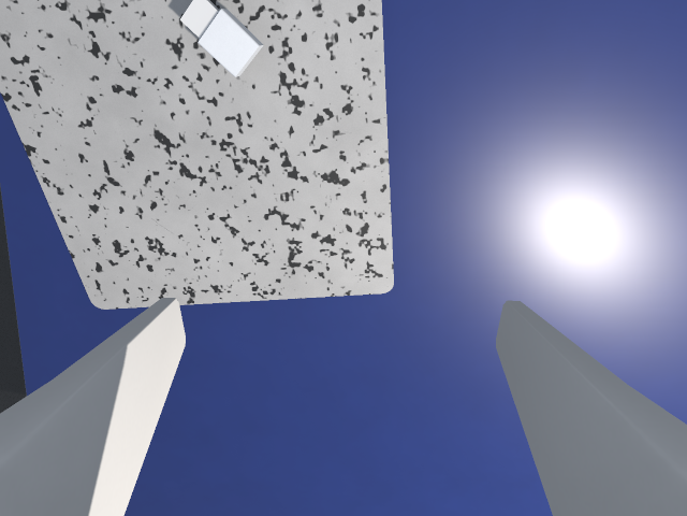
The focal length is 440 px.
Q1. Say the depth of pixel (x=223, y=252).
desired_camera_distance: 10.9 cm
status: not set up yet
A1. 35.9 cm

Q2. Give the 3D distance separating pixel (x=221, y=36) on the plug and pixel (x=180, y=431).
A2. 39 cm

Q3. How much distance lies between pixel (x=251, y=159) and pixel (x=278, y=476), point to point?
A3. 36.5 cm

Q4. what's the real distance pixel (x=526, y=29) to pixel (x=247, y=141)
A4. 20 cm

